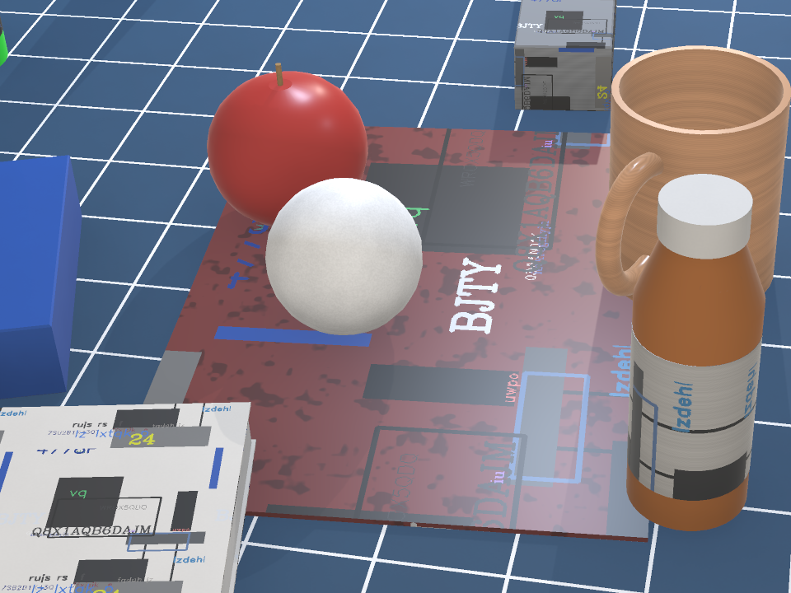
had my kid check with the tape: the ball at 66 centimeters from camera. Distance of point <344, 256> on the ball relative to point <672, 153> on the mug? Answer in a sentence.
It comes to 13.6 centimeters.
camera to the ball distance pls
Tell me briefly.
66 centimeters.
